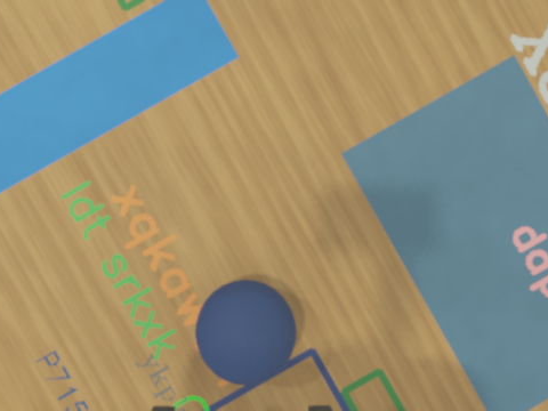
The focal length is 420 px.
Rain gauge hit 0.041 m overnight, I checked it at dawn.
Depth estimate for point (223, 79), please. 0.183 m
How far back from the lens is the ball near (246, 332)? 0.146 m
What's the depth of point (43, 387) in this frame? 0.177 m
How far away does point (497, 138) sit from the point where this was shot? 0.194 m
